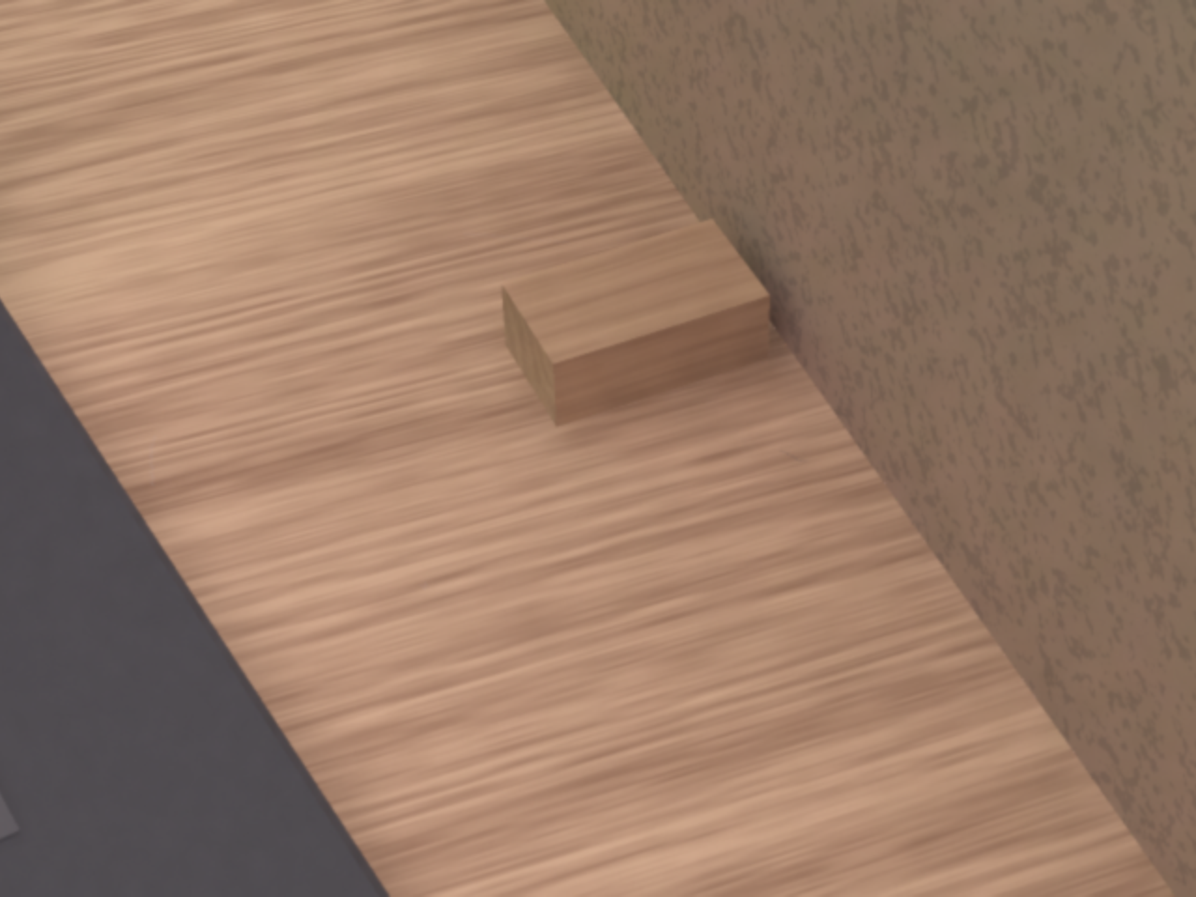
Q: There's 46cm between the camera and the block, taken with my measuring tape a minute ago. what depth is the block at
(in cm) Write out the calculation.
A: Distance from the camera ≈ 46.0 cm, as given
There's nothing to calculate: the depth is 46.0 cm.
